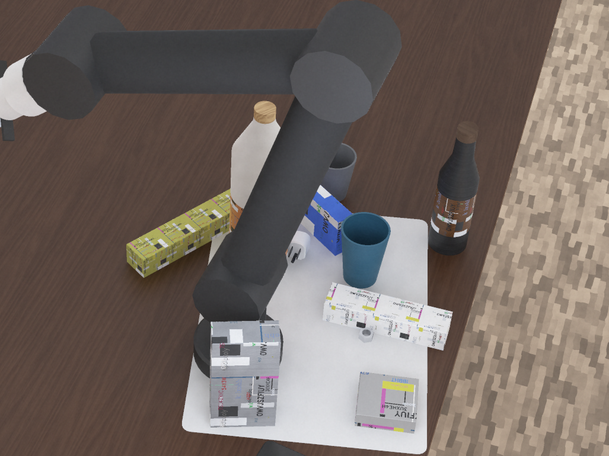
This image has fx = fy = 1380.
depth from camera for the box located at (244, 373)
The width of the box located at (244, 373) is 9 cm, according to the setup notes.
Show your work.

Real size ~ 9.0 cm, as given
Opposite edges: (209, 373), (278, 374)
Apparent size = sqrt((278 - 209)**2 + (374 - 373)**2) = 69 px
Distance = focal length * real size / apparent size = 1380 * 9.0 / 69 = 180.0 cm
